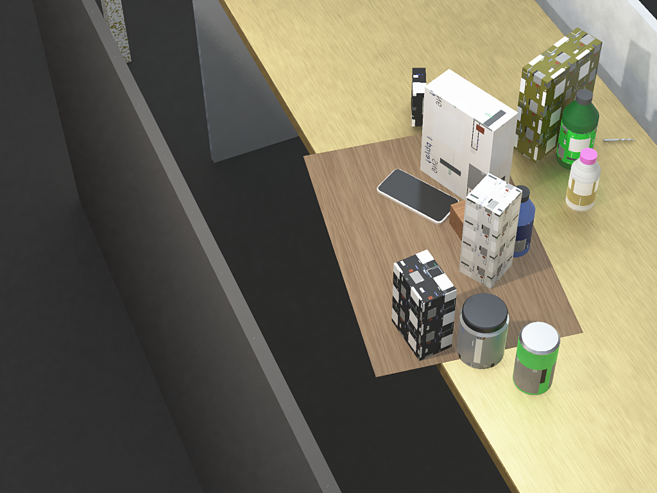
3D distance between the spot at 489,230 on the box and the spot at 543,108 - 0.32 m.
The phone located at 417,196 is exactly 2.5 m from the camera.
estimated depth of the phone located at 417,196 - 2.5 m.
